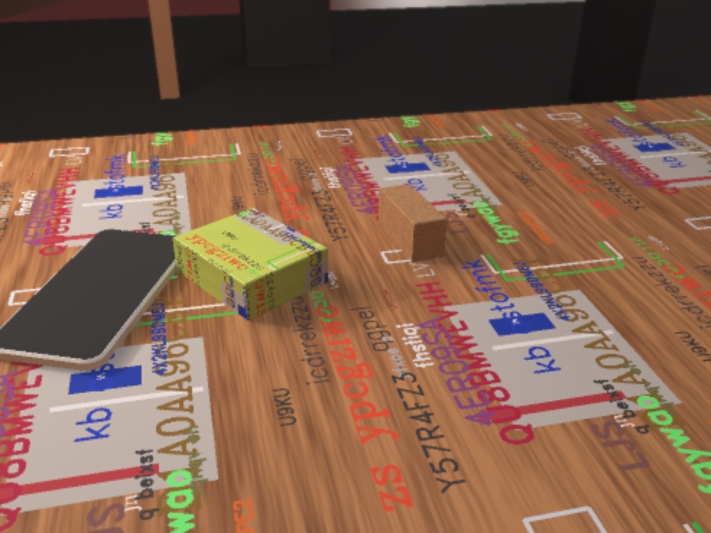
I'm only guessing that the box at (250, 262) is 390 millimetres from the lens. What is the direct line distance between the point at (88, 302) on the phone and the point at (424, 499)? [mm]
258

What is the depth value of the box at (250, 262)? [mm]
491

